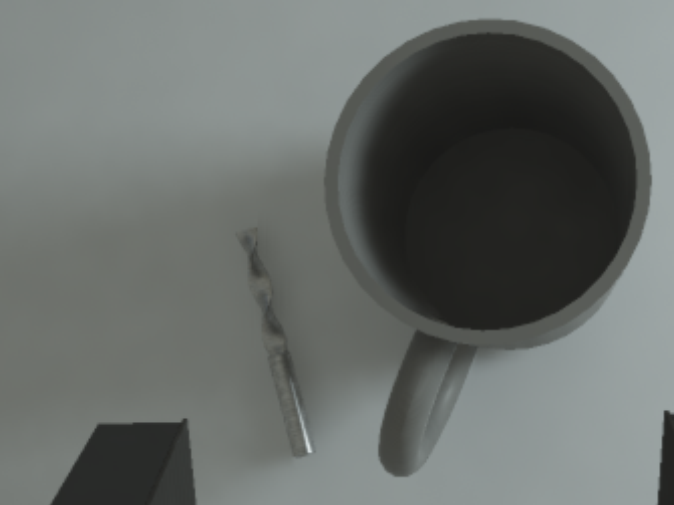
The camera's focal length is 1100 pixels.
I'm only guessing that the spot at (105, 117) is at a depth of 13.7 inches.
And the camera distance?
14.1 inches.
